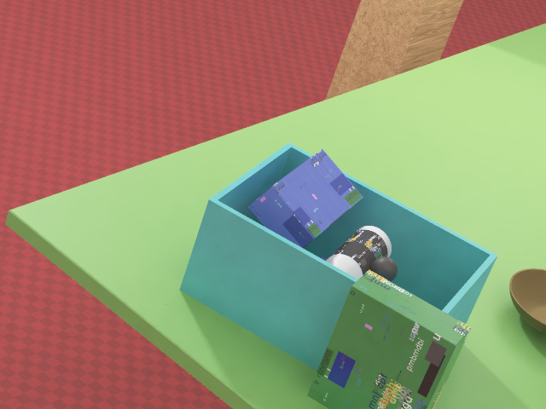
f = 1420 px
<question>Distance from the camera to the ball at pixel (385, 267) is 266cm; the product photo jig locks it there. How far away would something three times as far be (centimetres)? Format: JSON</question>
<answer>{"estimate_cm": 798}</answer>
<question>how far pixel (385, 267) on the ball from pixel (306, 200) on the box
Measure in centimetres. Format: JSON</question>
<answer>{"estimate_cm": 19}</answer>
